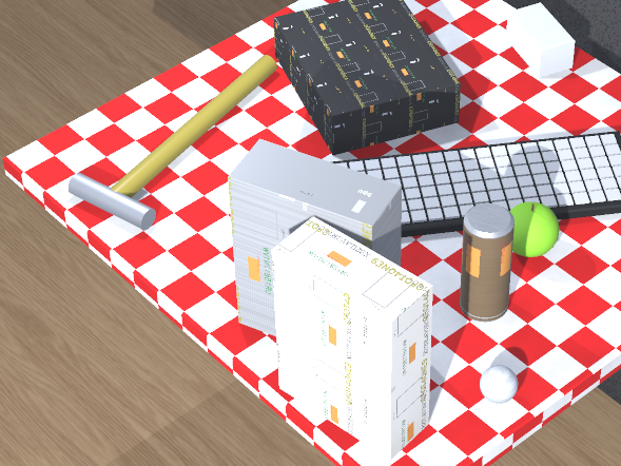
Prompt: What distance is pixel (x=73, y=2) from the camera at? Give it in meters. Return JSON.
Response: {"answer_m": 3.48}

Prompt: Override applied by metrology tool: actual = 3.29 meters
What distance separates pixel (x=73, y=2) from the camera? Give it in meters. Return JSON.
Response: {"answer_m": 3.29}

